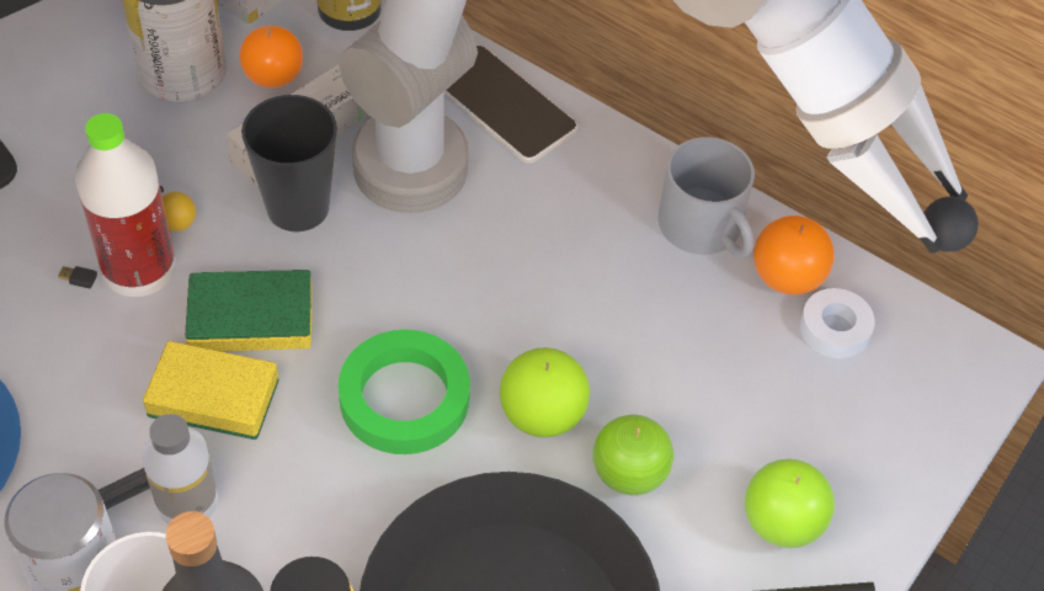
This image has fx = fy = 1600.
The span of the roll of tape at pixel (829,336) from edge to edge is 0.06 meters.
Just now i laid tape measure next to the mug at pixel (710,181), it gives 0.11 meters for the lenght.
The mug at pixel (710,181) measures 0.08 meters across.
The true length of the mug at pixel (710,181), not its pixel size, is 0.11 meters.
